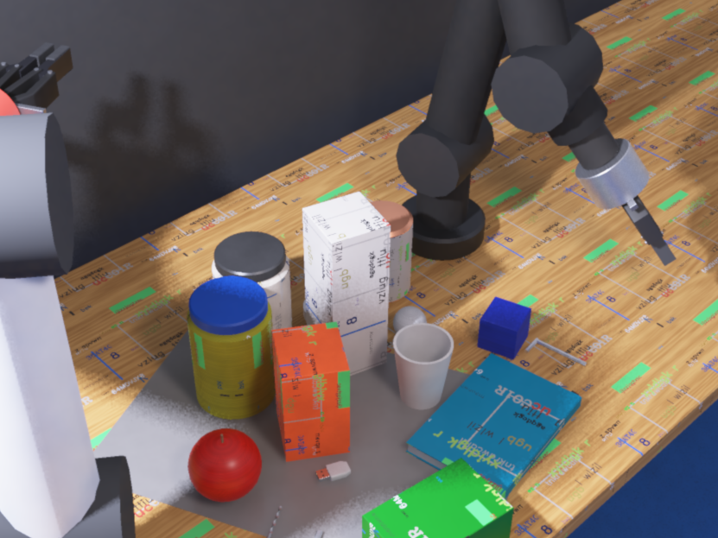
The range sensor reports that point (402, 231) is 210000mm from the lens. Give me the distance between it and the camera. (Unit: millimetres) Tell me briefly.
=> About 1285mm, going by the photo. Is 210000mm a typo?
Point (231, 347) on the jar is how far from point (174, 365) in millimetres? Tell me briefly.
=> About 165mm, straight-line.
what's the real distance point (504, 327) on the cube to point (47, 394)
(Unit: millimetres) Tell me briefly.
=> Roughly 605mm.
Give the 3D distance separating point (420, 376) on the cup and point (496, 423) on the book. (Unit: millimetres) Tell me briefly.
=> About 98mm, straight-line.
